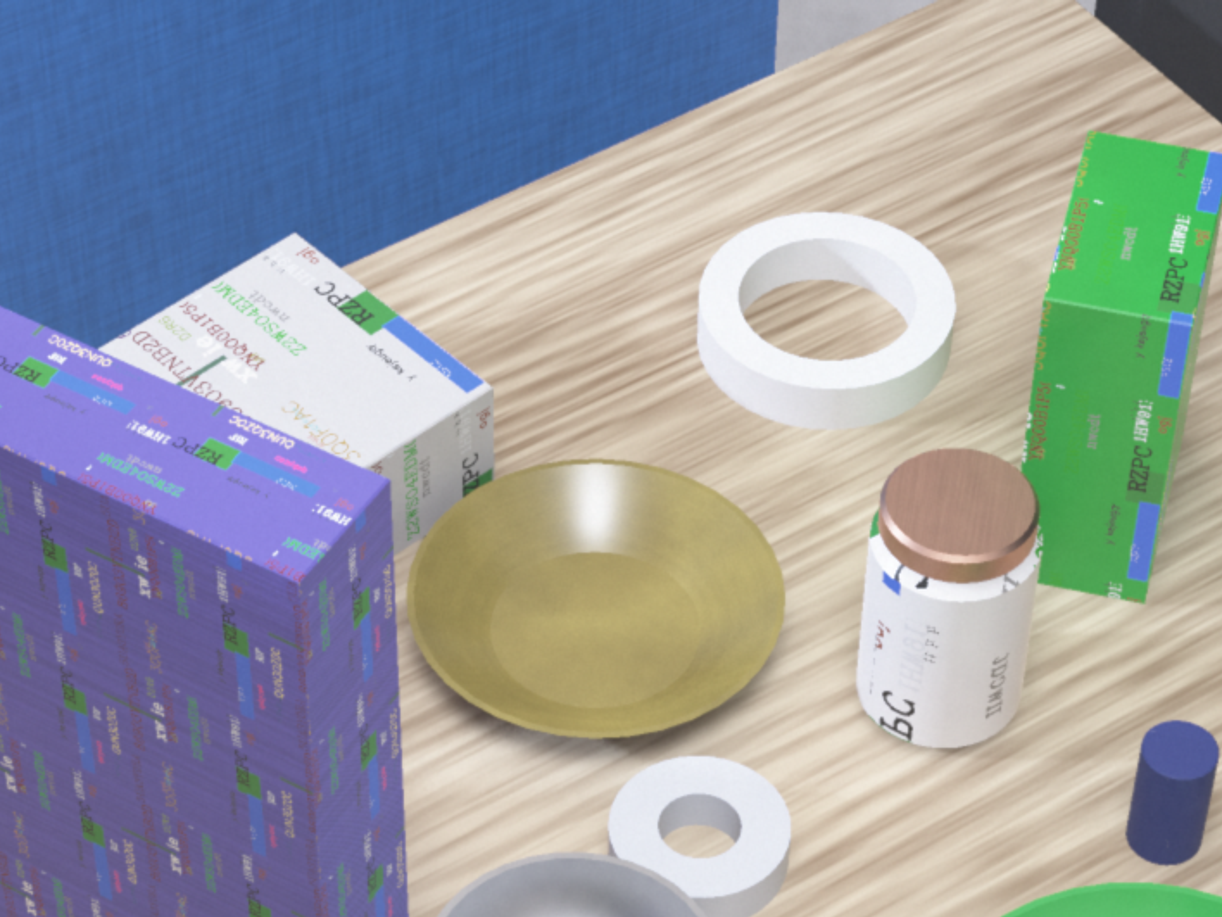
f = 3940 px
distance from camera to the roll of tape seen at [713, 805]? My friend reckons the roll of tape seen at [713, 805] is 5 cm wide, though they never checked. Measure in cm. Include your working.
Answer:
Real size ≈ 7.2 cm
Edges: (632, 779), (783, 882)
Size in pixels = √((783 − 632)² + (882 − 779)²) = 183 px
Depth = focal length × real size / size in pixels = 3940 × 7.2 / 183 = 155.0 cm
